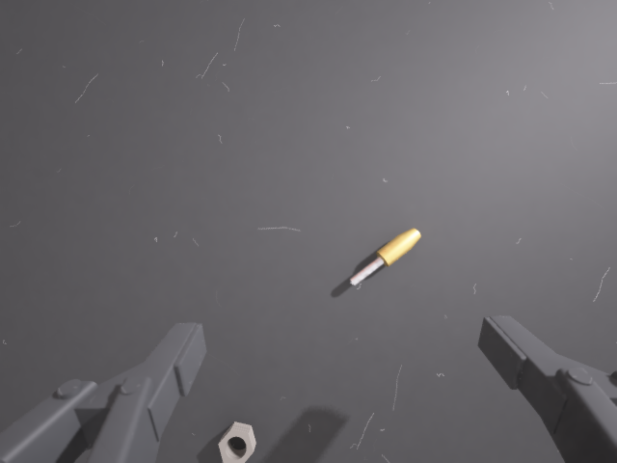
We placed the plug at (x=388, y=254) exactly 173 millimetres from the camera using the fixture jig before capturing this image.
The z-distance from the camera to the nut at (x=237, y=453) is 165 millimetres.
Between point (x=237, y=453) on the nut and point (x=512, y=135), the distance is 259 millimetres.
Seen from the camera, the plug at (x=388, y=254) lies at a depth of 173 millimetres.
